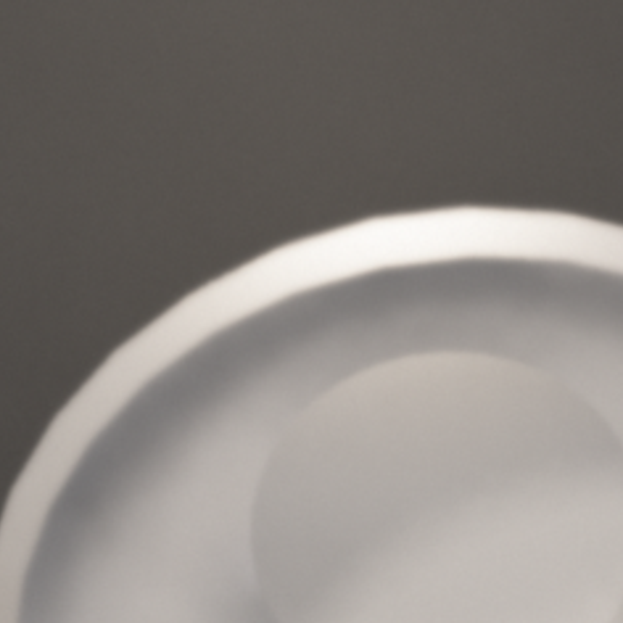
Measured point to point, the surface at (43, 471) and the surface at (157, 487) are 23 millimetres apart.
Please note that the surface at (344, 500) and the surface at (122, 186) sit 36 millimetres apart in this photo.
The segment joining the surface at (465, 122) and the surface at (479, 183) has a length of 6 millimetres.
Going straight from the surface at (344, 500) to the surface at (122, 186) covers 36 millimetres.
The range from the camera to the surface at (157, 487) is 100 millimetres.
